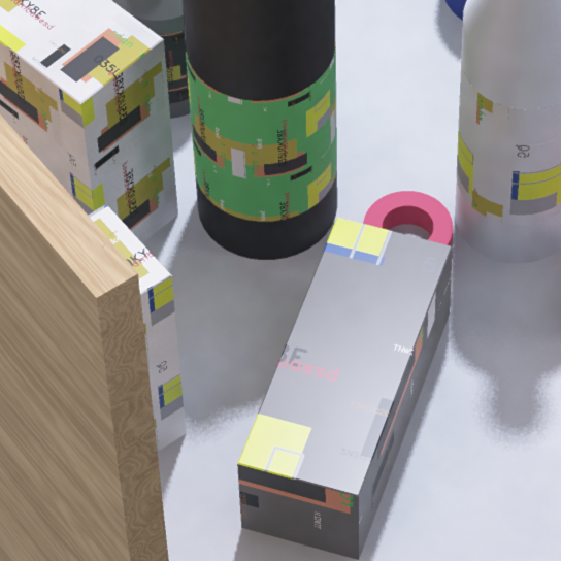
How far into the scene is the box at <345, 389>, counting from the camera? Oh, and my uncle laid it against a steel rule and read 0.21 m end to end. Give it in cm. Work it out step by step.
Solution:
Actual span = 21.0 cm (as stated)
Edge pixels: (287, 540), (400, 233)
Span in pixels = √((400 - 287)² + (540 - 233)²) = 327 px
Focal length ≈ 2930 px
Distance from the camera = focal length · actual span / span in pixels = 2930 · 21.0 / 327 = 188.2 cm
